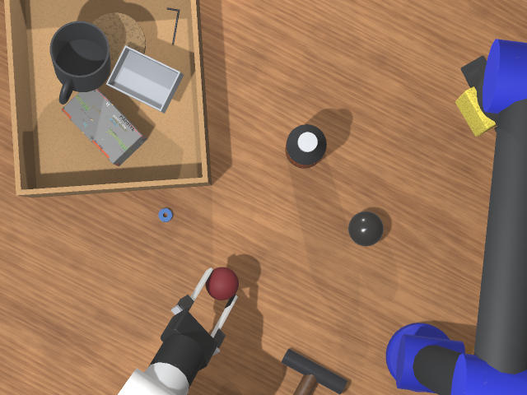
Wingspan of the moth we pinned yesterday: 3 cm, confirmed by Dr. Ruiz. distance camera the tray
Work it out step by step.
Real size ~ 7.0 cm
Endpoints: (135, 98), (154, 59)
Size in pixels = sqrt((154 - 135)**2 + (98 - 59)**2) = 43 px
Focal length ~ 1090 px
Distance = focal length * real size / size in pixels = 1090 * 7.0 / 43 = 177.4 cm
